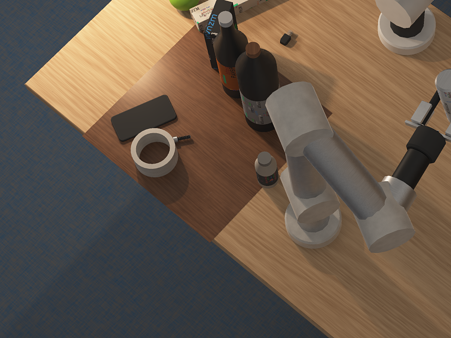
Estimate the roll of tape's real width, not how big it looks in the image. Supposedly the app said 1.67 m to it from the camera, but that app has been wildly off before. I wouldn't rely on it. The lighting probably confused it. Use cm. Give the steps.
Depth ≈ 280.2 cm
Edges: (134, 161), (175, 143)
Size in the image = √((175 - 134)² + (161 - 143)²) = 45 px
Focal length ≈ 1270 px
True size = depth · size in the image / focal length = 280.2 · 45 / 1270 = 9.9 cm
